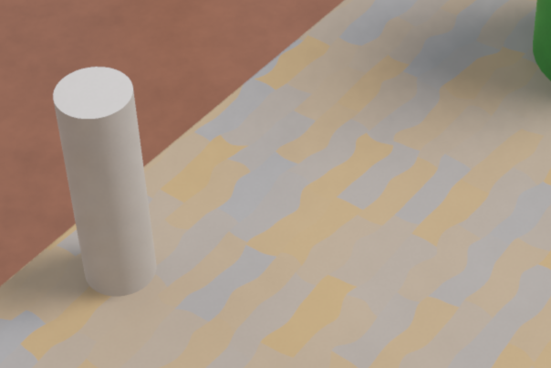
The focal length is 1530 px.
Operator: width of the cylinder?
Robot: Probably around 0.021 m.
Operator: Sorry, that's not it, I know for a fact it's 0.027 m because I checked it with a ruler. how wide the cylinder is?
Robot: 0.027 m, as you mentioned.
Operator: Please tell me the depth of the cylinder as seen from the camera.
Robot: 0.547 m from the camera.
